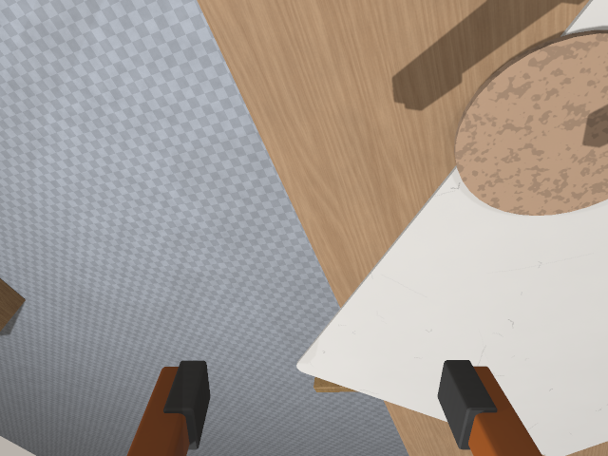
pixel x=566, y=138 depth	6.9 in
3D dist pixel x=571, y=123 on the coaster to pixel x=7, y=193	74.4 in
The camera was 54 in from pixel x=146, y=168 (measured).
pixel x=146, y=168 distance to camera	54 in
